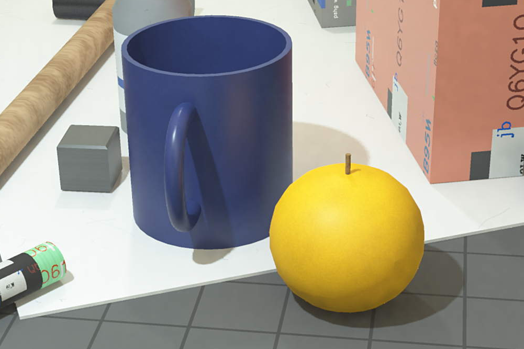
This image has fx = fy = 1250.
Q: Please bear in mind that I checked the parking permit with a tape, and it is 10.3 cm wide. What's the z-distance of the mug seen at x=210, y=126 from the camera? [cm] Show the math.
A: Physical size ≈ 8.8 cm
Opposite edges: (127, 132), (292, 132)
Apparent size = 292 - 127 = 165 px
Distance = focal length * physical size / apparent size = 1250 * 8.8 / 165 = 66.7 cm
